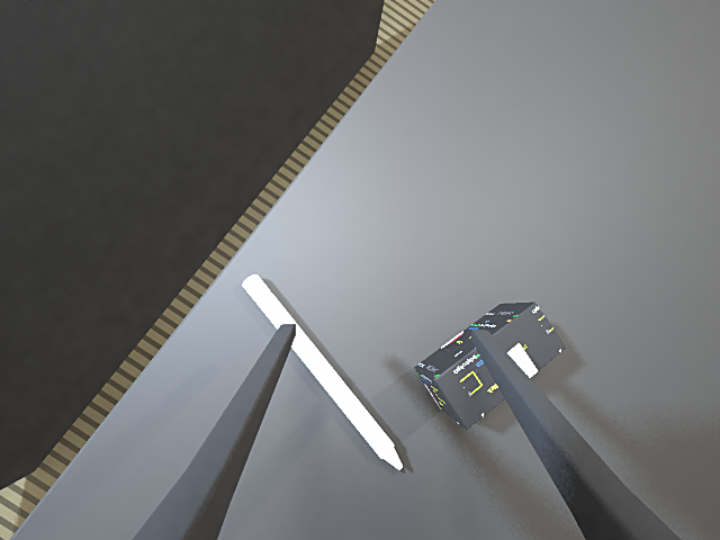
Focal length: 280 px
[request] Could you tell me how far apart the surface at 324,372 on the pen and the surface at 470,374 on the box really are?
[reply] 7.6 centimetres
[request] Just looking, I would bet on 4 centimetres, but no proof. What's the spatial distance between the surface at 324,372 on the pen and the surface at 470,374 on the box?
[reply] 7.6 centimetres
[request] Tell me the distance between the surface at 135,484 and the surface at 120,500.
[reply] 0.9 centimetres
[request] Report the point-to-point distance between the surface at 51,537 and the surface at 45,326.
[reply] 58.6 centimetres
